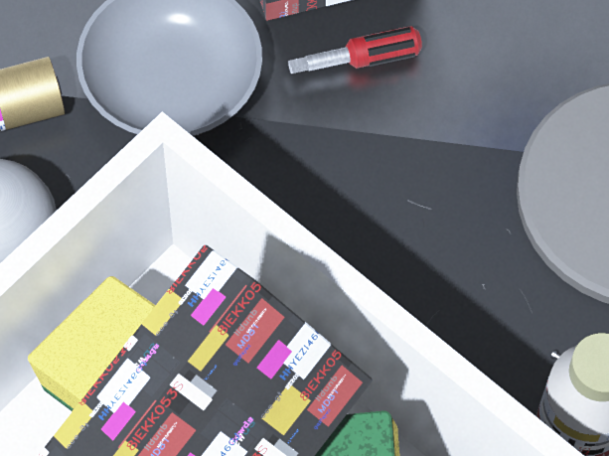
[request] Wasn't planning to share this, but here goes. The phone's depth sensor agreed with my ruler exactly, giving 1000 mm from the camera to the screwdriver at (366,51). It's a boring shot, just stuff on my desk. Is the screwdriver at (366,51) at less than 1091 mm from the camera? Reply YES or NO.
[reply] YES.
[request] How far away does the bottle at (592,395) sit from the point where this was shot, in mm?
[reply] The camera is 853 mm from the bottle at (592,395).
